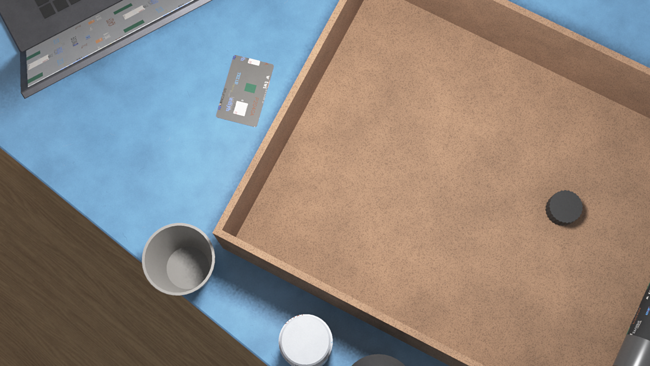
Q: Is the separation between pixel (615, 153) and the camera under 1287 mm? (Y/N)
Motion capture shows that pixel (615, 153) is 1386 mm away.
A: N
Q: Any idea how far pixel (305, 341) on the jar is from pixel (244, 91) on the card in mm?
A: Straight line: 390 mm.
